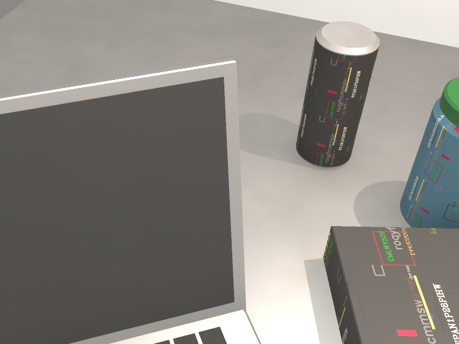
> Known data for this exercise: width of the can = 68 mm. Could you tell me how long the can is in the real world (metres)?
0.182 m end to end.
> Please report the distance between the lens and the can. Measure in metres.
That's 0.693 m.
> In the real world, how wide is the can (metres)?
From what you told me, 0.068 m.
